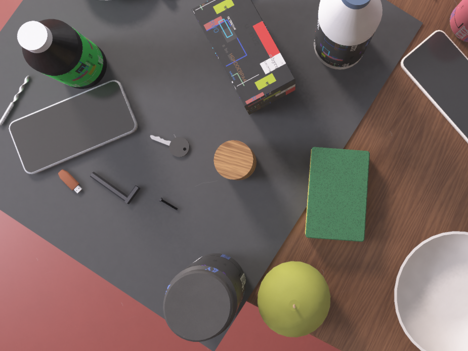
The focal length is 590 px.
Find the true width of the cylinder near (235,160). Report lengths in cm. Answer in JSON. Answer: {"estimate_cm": 4.7}
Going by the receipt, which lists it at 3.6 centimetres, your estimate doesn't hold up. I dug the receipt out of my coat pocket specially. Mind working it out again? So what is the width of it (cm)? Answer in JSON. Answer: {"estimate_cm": 3.6}
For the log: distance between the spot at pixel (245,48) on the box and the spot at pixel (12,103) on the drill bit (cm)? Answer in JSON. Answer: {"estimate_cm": 23.1}
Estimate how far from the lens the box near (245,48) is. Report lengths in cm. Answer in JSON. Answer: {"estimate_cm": 50.8}
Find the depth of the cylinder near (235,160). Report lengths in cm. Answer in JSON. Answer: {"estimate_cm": 50.8}
